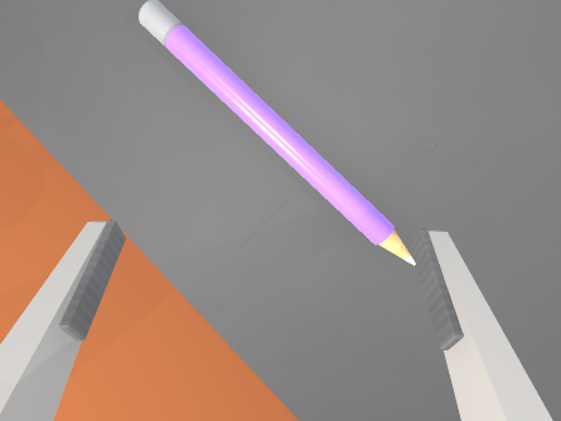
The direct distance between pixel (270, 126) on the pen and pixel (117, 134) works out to 6.6 centimetres.
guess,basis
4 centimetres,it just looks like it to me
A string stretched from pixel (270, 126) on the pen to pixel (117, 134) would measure 6.6 centimetres.
